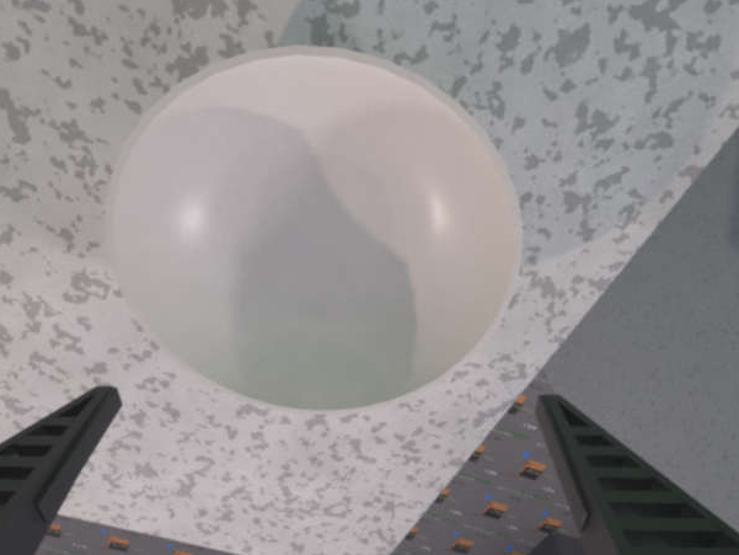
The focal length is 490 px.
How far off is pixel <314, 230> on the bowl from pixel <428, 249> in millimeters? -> 57
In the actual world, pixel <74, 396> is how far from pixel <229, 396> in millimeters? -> 93
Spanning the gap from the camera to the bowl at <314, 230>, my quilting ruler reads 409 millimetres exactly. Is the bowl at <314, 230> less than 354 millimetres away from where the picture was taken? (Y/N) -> N
